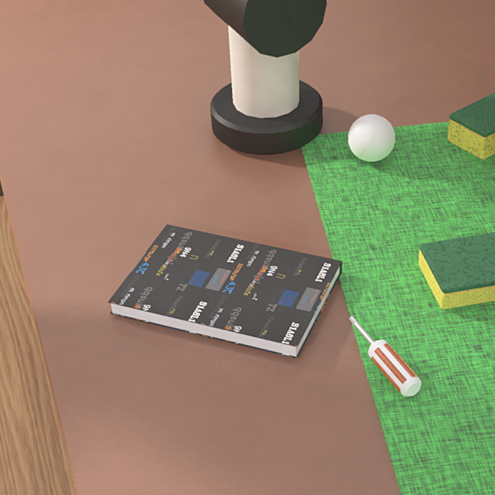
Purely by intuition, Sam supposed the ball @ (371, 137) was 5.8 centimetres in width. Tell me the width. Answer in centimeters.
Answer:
Approximately 5.2 centimetres.
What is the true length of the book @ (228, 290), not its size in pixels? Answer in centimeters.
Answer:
Approximately 19.1 centimetres.
